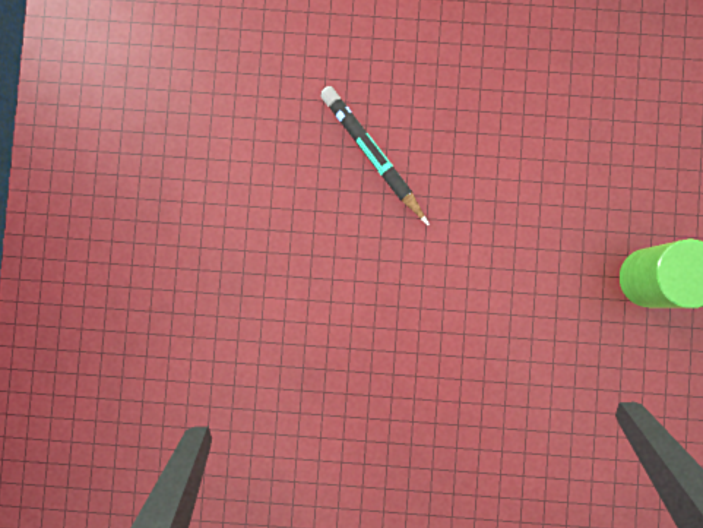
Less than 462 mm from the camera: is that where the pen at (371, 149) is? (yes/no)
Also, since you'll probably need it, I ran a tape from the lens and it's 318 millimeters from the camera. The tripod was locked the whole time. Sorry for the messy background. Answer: yes
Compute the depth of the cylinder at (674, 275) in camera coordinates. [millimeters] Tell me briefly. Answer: The cylinder at (674, 275) is at a depth of 264 mm.
